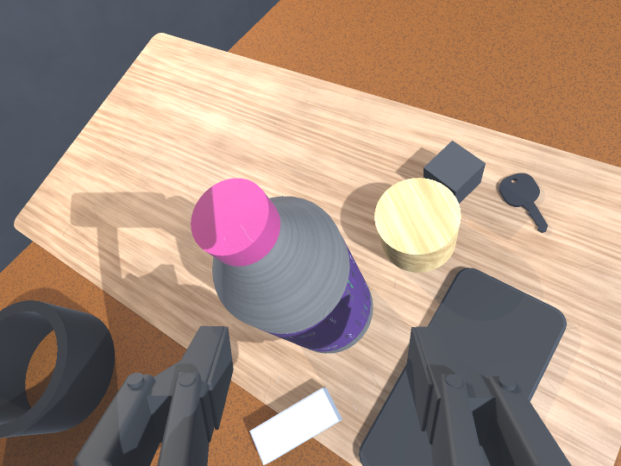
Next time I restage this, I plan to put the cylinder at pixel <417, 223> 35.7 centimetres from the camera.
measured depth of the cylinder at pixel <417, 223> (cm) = 25.9
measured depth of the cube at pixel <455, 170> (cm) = 27.8
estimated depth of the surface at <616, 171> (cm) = 27.9
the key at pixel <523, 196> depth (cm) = 28.6
